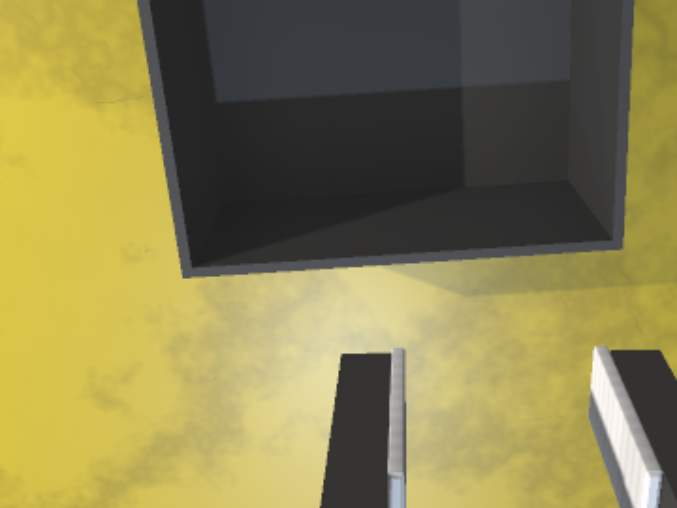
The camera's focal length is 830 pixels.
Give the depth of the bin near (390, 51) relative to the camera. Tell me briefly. Relative to the camera, the bin near (390, 51) sits at a depth of 14.7 inches.
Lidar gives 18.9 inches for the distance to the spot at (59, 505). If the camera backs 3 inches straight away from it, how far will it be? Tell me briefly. Going by the figure you gave, it's 21.9 inches.
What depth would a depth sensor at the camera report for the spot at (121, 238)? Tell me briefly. Seen from the camera, the spot at (121, 238) lies at a depth of 16.4 inches.
